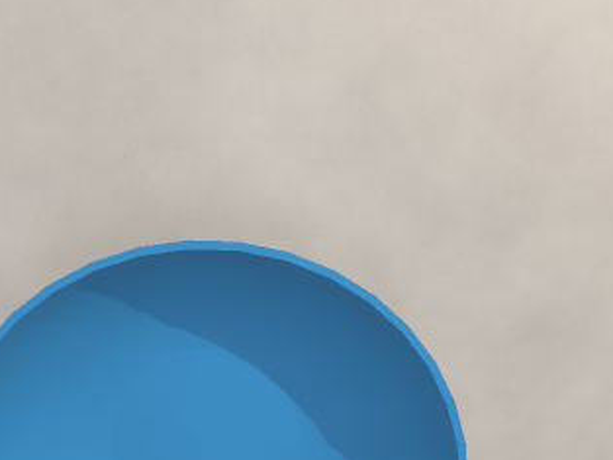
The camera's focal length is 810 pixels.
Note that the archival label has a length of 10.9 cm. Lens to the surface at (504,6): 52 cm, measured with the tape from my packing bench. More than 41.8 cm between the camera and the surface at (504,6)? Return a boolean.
true
